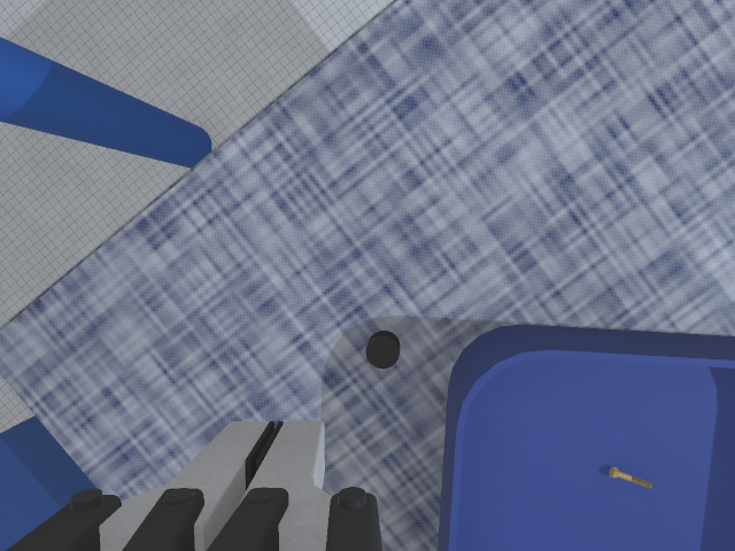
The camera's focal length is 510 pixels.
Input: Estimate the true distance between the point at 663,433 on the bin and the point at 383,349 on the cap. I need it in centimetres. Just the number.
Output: 14.7
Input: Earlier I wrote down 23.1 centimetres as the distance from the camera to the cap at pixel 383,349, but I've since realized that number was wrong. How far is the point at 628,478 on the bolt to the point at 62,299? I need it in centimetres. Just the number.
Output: 30.1
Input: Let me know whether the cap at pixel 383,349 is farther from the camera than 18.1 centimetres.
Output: Yes
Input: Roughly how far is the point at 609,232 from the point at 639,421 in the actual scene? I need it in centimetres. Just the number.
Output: 9.6
